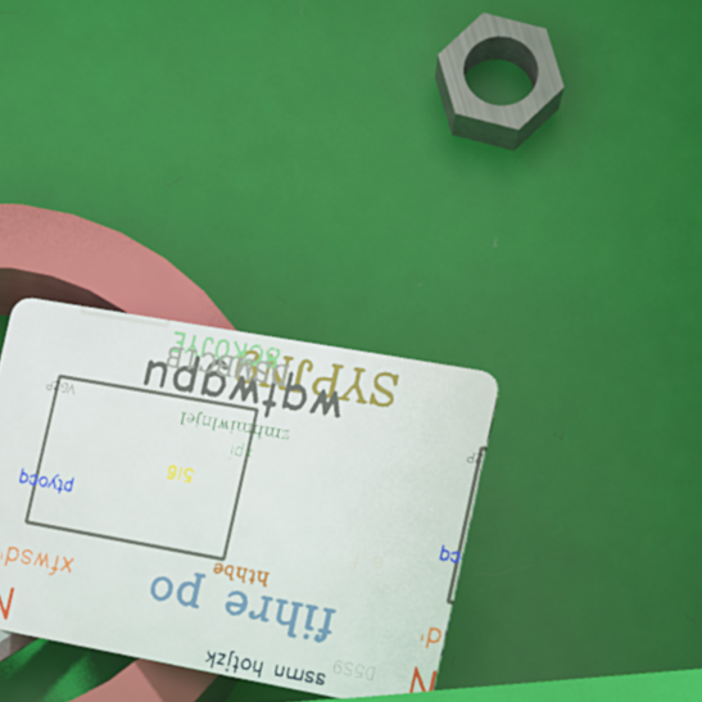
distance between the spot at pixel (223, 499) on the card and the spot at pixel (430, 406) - 0.037 meters
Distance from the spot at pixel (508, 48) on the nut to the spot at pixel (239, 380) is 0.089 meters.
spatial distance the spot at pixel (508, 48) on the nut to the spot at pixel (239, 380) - 0.089 meters
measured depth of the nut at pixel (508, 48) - 0.66 meters
